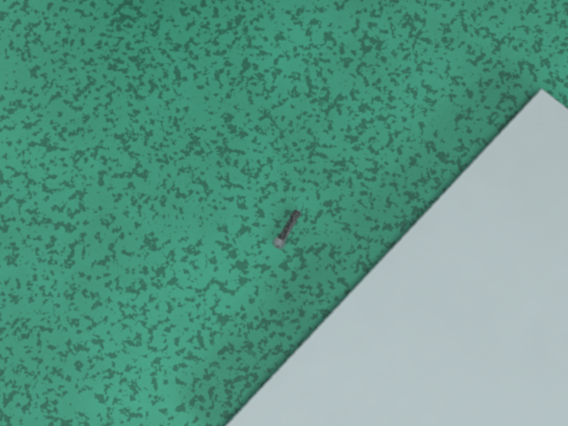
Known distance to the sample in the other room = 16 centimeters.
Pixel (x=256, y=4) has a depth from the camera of 68.2 centimeters.
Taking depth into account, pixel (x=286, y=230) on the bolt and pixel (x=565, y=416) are 15.1 centimeters apart.
